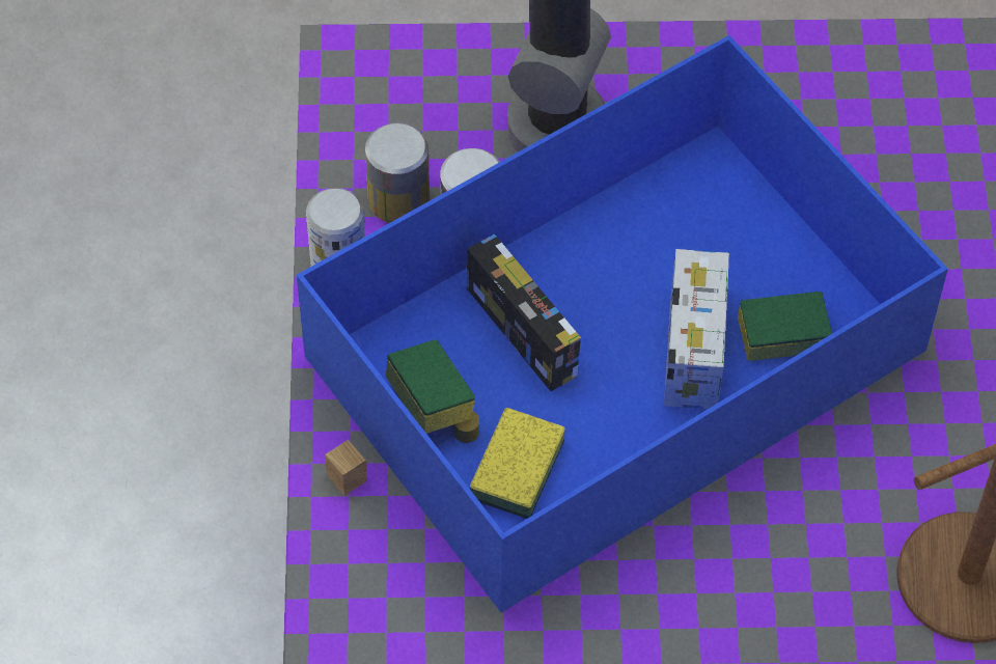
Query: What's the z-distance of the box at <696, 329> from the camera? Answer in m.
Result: 3.01 m
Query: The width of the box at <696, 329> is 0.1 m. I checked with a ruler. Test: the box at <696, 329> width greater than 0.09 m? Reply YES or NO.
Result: YES
